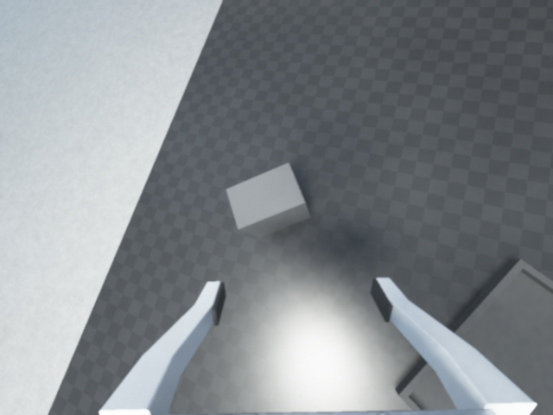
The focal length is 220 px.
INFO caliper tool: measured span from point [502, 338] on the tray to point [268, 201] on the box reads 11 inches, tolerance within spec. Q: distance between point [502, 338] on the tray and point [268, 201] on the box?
11 inches
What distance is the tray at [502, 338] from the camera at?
9 inches
